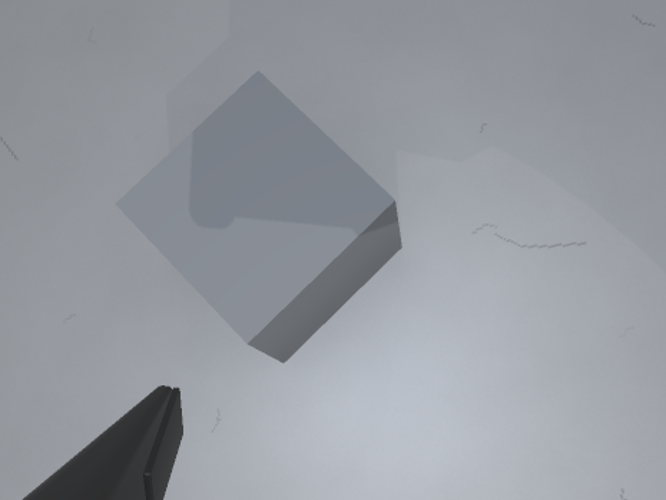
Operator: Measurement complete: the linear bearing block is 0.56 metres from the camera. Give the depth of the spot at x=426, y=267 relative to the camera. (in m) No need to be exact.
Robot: Roughly 0.26 metres.
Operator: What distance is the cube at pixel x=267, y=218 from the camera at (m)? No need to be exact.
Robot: Roughly 0.21 metres.
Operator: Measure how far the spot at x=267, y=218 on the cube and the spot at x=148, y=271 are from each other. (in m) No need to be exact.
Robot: Roughly 0.07 metres.
